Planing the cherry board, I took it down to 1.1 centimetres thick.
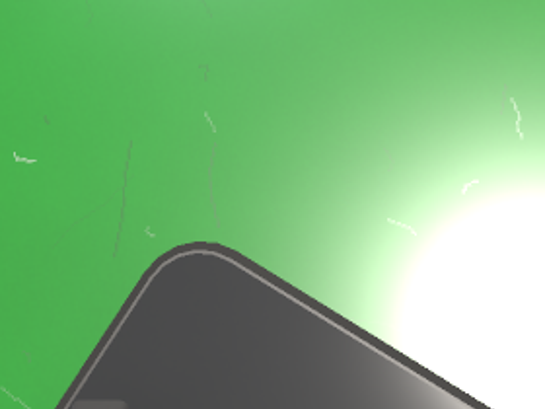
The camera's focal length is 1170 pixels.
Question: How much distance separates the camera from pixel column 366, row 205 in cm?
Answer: ~18.2 centimetres

